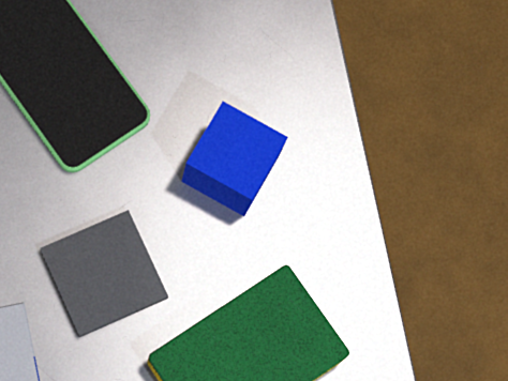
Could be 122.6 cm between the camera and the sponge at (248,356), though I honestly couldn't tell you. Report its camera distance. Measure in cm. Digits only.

104.2

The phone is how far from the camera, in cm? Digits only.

110.9

